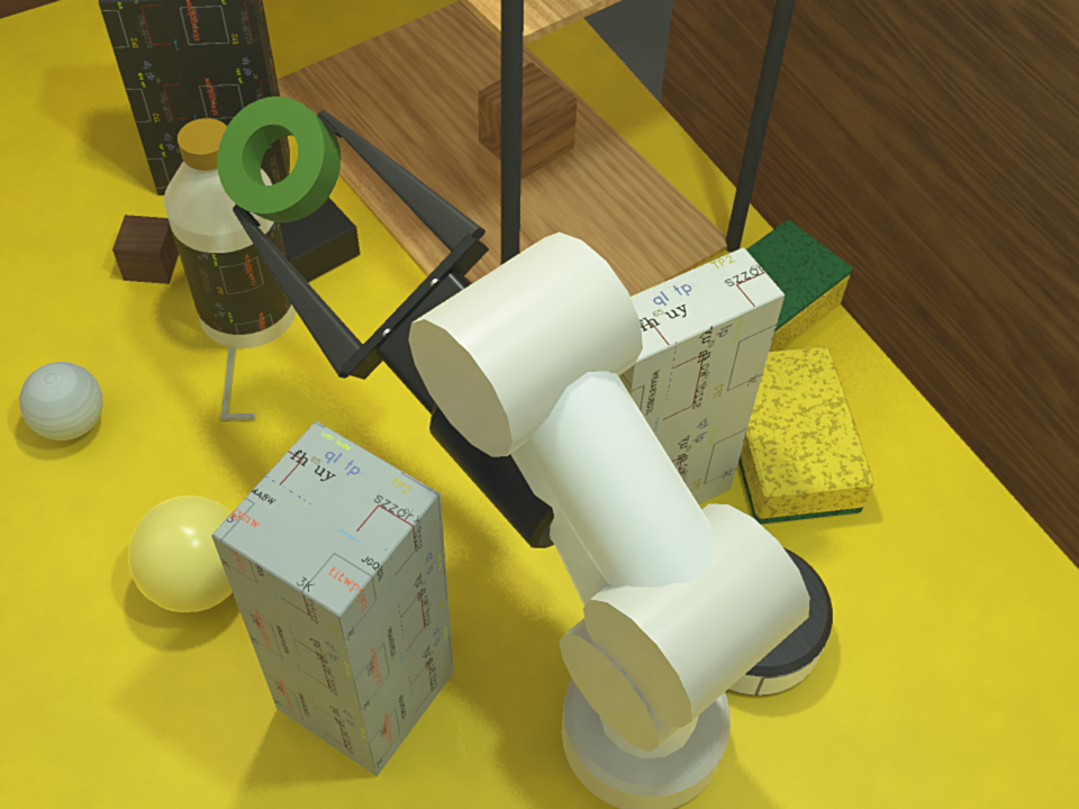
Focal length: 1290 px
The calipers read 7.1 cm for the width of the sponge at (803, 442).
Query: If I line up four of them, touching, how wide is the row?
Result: It works out to 28.4 cm.
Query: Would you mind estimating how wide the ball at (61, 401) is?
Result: 4.8 cm wide.
